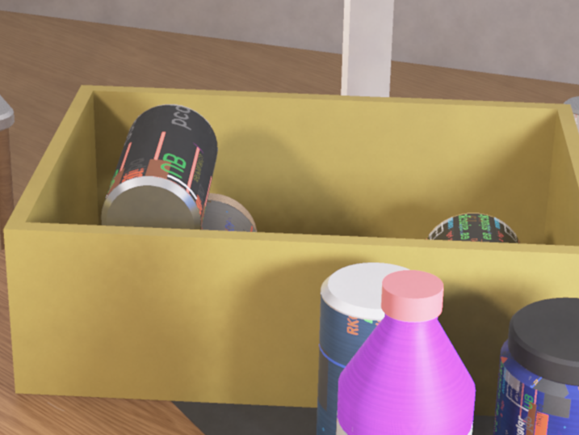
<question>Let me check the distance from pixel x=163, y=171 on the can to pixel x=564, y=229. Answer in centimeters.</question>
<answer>30</answer>
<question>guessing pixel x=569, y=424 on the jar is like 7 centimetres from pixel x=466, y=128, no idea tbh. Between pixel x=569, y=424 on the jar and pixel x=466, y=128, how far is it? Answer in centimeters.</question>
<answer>40</answer>
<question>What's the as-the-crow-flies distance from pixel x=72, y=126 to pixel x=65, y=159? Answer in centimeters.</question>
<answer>4</answer>
